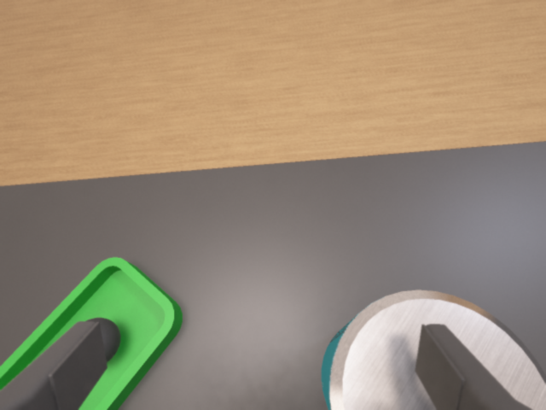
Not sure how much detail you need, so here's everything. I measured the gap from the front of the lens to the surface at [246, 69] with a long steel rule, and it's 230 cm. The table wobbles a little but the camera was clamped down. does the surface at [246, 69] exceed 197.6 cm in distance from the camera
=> Yes.
